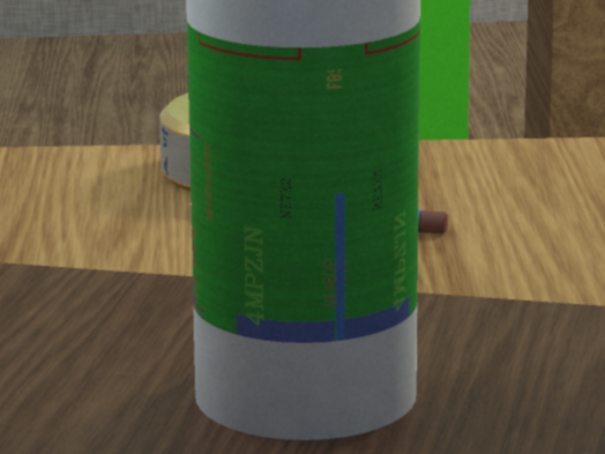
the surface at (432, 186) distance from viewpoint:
1230 millimeters
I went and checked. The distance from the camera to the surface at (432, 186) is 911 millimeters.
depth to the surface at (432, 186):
911 millimeters
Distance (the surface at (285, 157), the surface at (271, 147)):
5 millimeters
